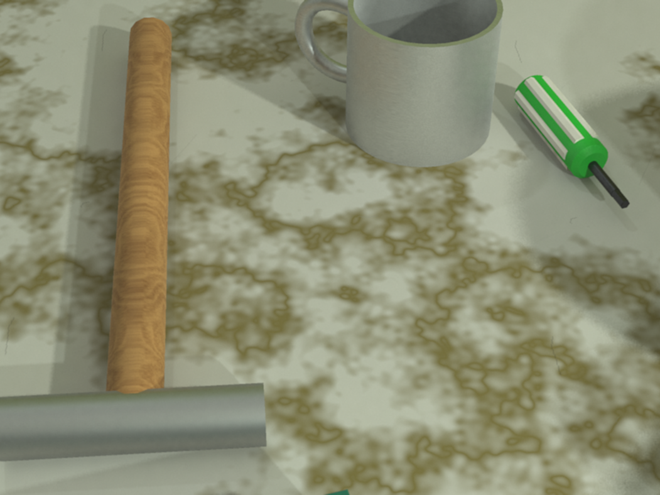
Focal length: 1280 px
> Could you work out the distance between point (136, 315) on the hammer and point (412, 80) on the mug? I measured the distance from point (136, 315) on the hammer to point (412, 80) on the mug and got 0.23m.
0.23m
